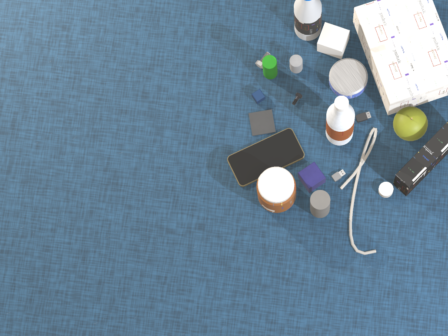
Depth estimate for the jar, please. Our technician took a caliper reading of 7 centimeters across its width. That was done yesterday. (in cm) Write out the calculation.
Actual size ≈ 7.0 cm (given)
Opposite edges: (256, 191), (295, 188)
Size in pixels = √((295 - 256)² + (191 - 188)²) = 39 px
Focal length ≈ 1500 px
Depth = focal length · actual size / size in pixels = 1500 · 7.0 / 39 = 269.2 cm
